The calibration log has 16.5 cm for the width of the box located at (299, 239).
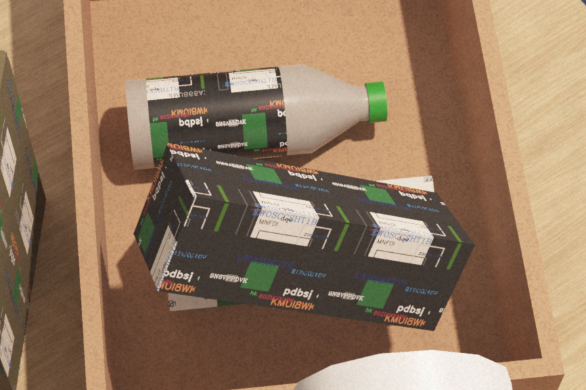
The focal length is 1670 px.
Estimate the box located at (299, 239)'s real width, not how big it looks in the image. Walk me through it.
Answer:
Actual size: about 16.5 cm (given)
So the width is 16.5 cm.
